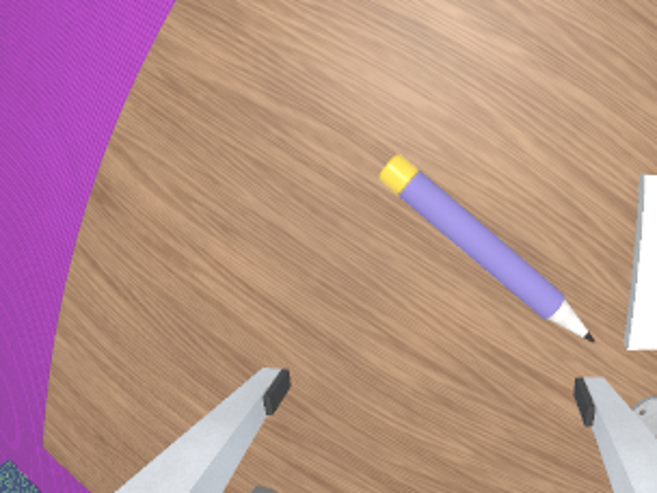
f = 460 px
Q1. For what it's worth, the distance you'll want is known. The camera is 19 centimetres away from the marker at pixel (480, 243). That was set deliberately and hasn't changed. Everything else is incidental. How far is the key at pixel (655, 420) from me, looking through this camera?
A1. 19 centimetres

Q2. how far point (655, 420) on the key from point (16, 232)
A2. 160 centimetres

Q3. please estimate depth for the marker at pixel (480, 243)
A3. 19 centimetres

